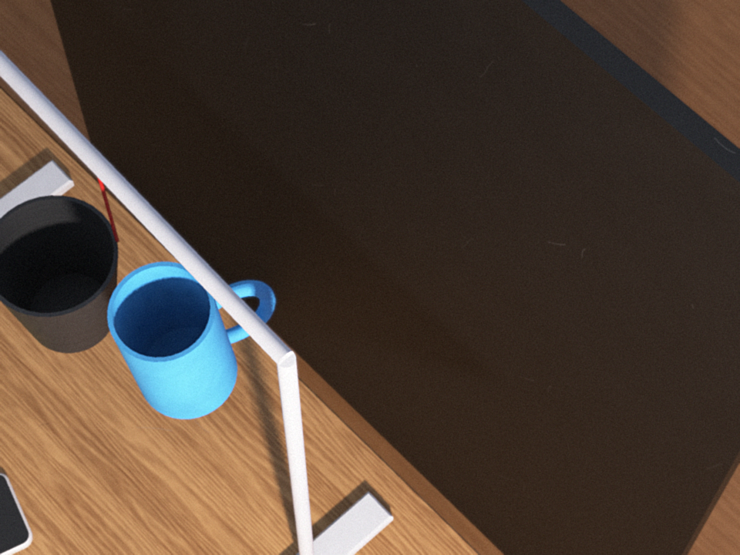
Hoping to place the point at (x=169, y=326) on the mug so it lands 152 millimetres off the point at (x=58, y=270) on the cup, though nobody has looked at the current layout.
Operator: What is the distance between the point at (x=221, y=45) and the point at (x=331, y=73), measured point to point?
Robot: 217 millimetres
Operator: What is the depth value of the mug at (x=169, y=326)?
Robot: 1180 millimetres
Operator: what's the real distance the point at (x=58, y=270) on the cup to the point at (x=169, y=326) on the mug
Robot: 151 millimetres
